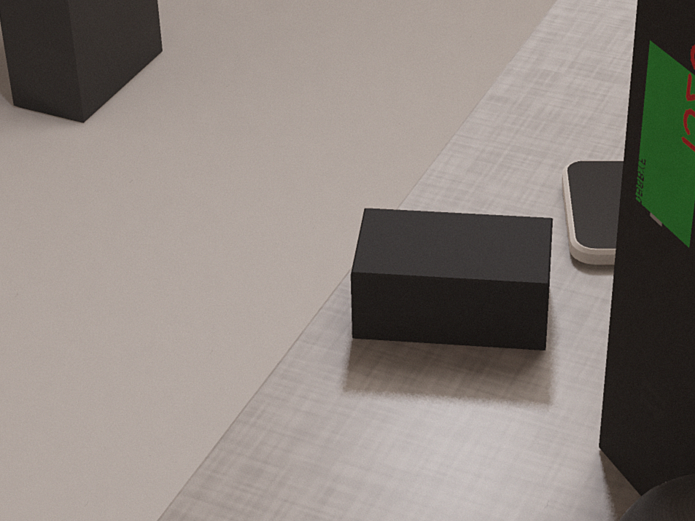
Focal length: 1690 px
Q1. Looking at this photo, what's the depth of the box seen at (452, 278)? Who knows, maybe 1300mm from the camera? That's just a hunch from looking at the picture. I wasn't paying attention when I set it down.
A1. 641mm, roughly.

